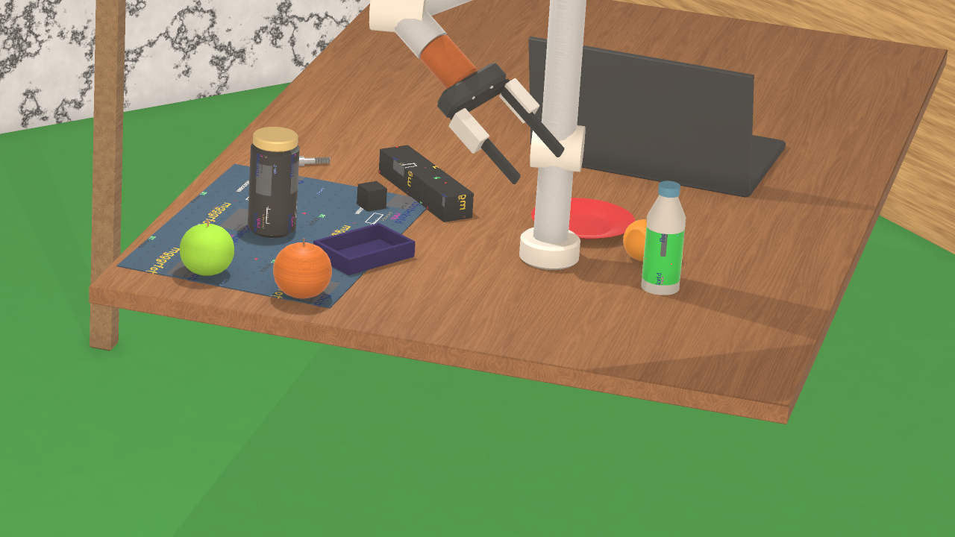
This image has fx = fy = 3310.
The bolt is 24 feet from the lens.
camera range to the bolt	24 feet
